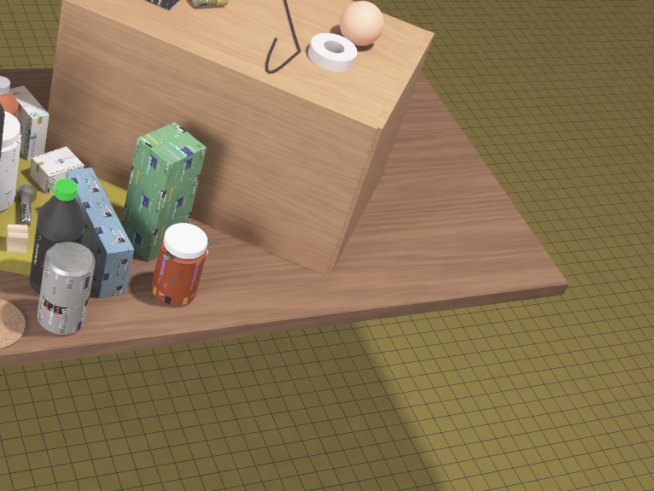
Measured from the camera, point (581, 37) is 4.4 m away.
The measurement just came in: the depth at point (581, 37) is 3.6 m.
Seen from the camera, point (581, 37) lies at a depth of 3.6 m.
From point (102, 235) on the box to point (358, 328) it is 1.1 m.
